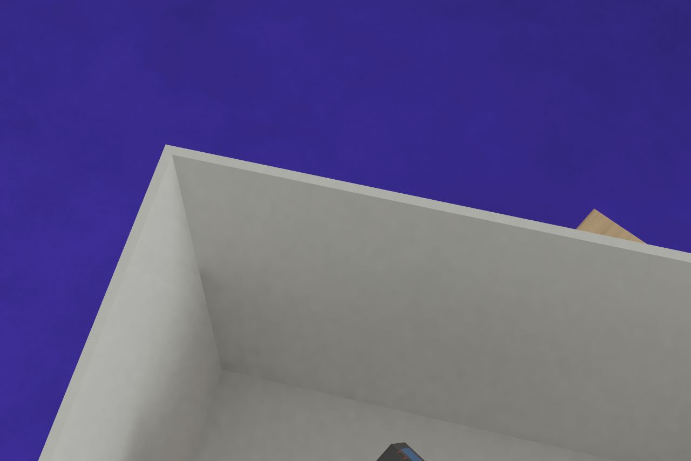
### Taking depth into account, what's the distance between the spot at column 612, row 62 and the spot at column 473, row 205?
~15.5 cm

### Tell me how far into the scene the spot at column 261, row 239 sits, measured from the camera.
~49.7 cm

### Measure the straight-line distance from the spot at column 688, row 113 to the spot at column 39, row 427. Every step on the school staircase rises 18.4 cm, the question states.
~45.7 cm

